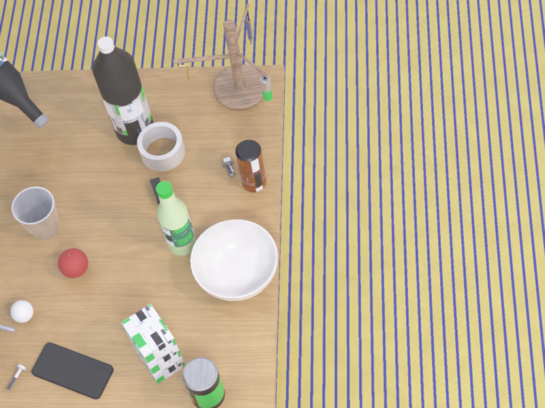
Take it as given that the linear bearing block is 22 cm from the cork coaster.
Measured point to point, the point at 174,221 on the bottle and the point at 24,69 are 136 cm apart.
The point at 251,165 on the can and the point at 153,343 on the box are 44 cm apart.
